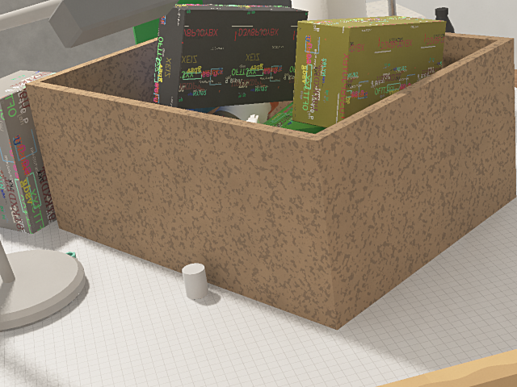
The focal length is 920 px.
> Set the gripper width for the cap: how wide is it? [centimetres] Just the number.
2
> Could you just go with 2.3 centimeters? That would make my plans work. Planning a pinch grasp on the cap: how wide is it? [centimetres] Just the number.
2
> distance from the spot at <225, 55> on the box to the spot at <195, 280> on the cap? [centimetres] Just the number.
22.1
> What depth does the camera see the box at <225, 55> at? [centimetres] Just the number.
88.9
